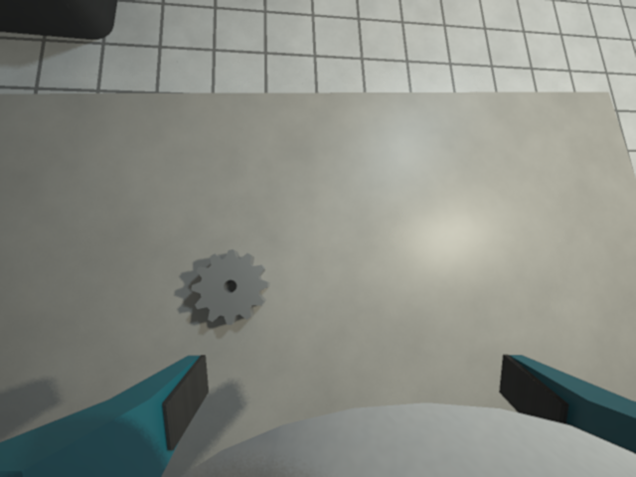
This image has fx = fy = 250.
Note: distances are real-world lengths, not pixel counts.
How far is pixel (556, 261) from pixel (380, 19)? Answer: Approximately 28.4 centimetres.
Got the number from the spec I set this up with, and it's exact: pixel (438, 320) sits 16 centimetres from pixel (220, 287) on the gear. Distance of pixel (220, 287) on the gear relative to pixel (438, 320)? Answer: The answer is 16 centimetres.
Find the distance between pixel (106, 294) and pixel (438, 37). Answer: 35.1 centimetres
